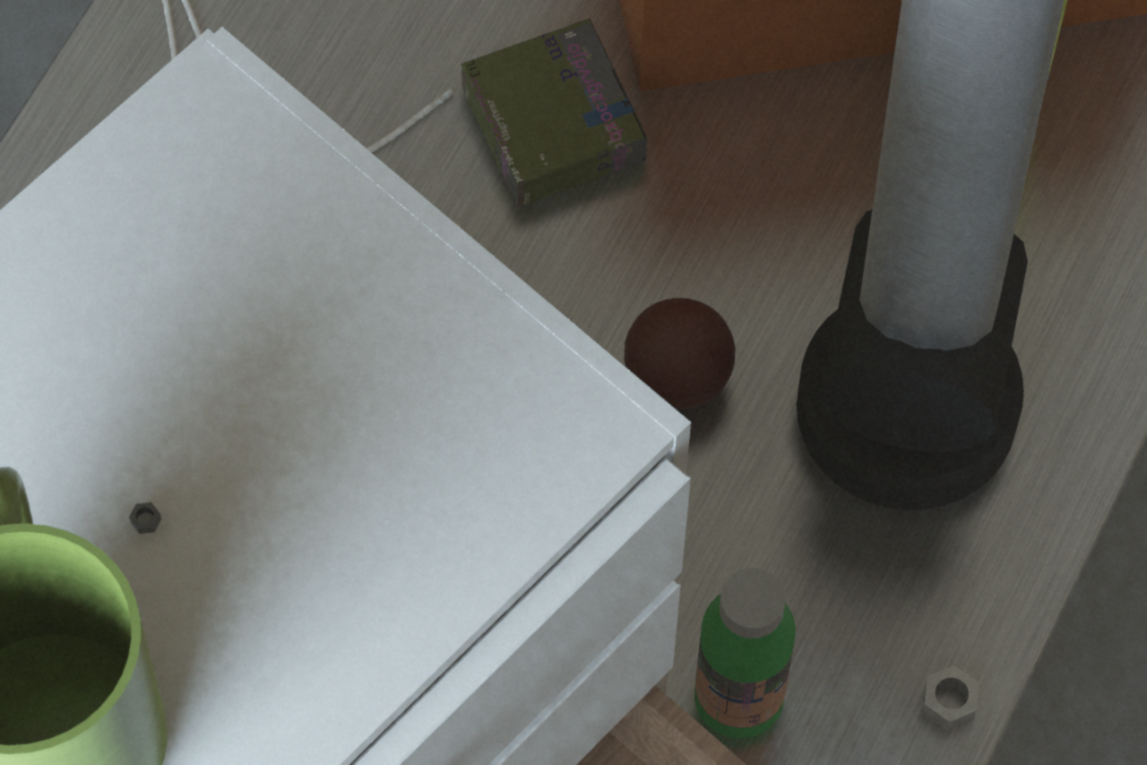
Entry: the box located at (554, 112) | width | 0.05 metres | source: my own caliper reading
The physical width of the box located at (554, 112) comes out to 0.05 metres.
